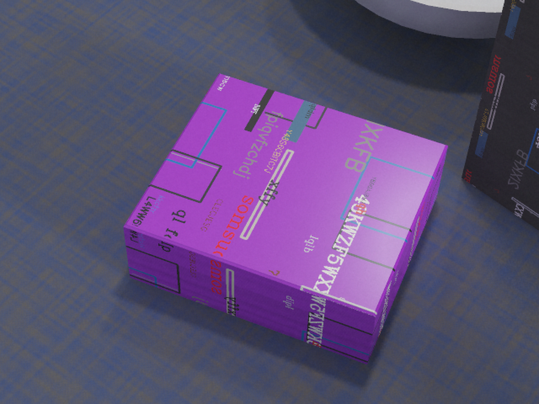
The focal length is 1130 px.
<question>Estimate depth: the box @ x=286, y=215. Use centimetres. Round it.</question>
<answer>36</answer>
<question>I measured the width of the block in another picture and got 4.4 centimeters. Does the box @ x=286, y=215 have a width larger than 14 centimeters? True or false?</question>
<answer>False.</answer>
